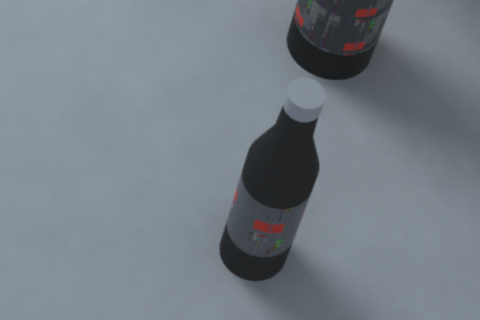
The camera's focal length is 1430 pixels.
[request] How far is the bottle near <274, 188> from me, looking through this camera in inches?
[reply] approx. 44.7 in
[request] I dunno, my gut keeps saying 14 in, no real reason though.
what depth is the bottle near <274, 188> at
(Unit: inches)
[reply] approx. 44.7 in
